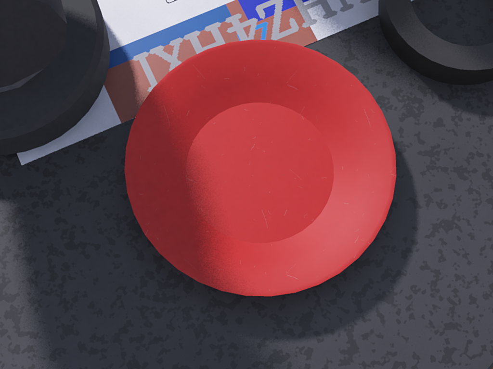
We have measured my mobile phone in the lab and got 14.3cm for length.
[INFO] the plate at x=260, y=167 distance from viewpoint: 55.2cm
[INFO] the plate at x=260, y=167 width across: 16.9cm
